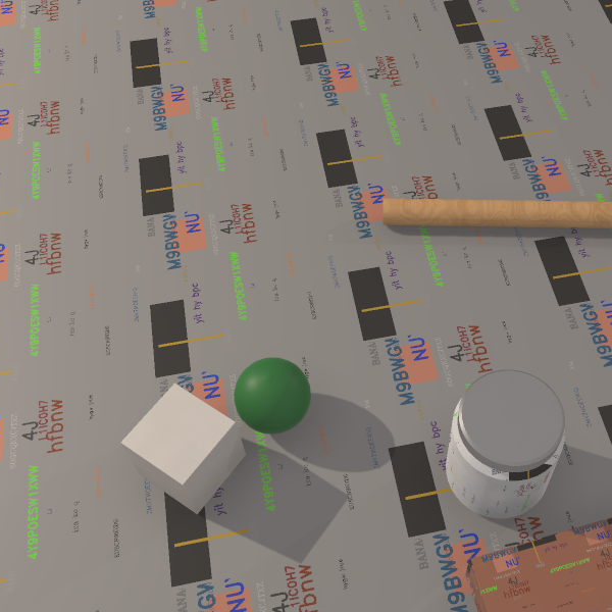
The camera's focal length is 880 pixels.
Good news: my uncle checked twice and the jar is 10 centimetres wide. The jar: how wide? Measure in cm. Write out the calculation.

Physical size = 10.0 cm (as stated)
So the width is 10.0 cm.
